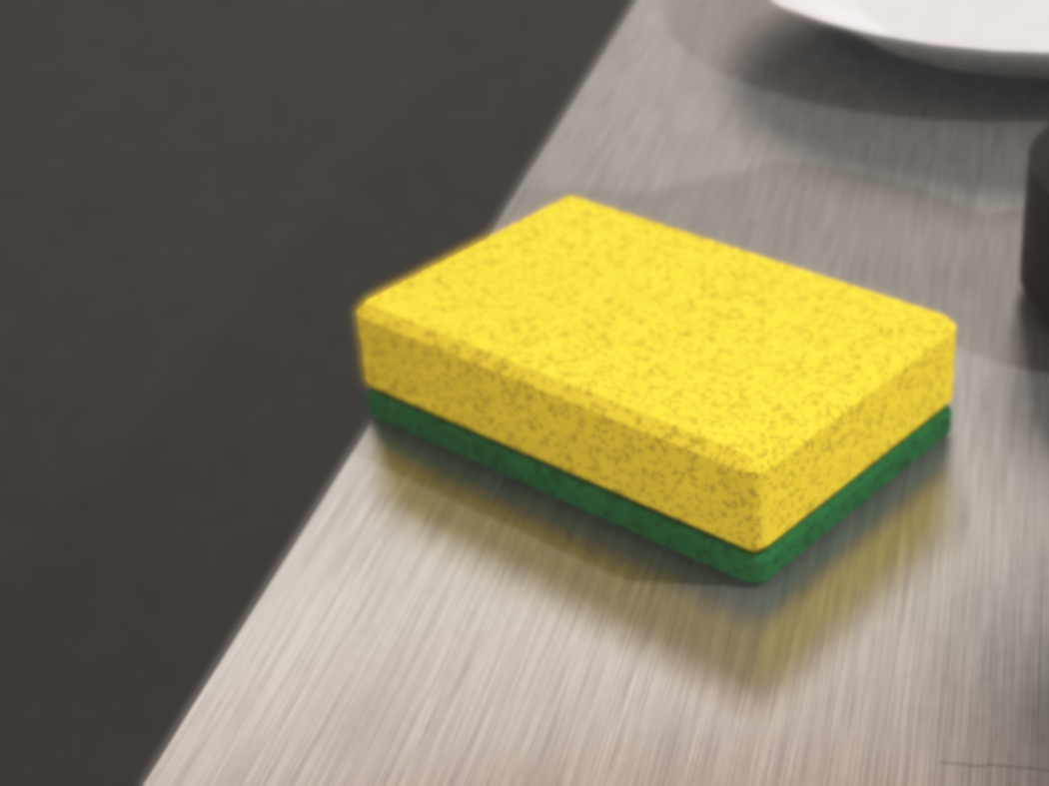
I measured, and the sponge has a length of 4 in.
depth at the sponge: 12 in.
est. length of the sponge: 4 in.
